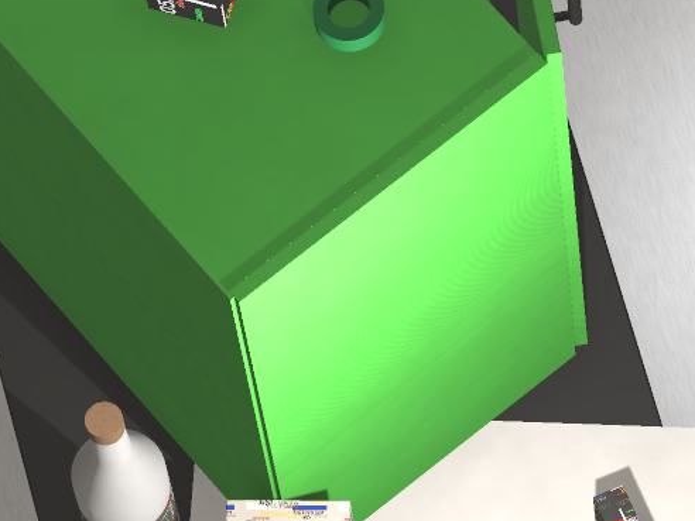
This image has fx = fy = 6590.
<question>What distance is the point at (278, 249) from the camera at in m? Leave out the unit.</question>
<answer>4.88</answer>
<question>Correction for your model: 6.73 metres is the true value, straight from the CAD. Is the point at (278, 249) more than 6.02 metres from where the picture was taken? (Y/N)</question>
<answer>Y</answer>
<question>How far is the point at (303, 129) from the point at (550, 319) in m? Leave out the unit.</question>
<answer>0.68</answer>
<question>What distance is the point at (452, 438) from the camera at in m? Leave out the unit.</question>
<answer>7.45</answer>
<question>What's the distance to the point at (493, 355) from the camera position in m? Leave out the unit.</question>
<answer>7.33</answer>
